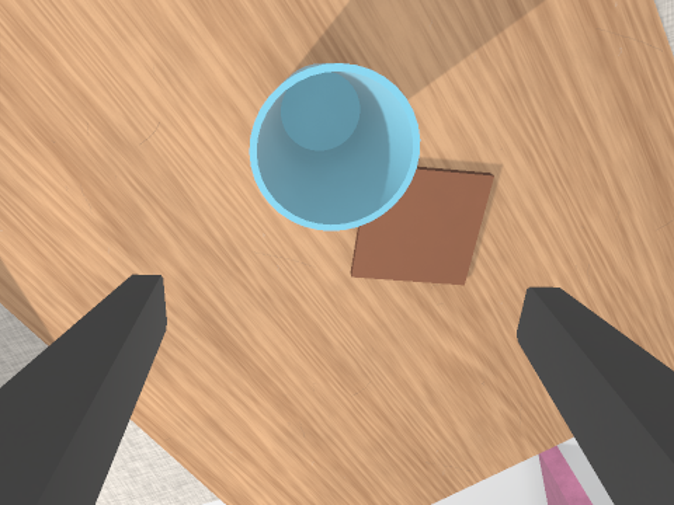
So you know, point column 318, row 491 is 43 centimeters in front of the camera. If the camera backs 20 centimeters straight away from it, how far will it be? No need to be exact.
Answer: It works out to 63 centimeters.
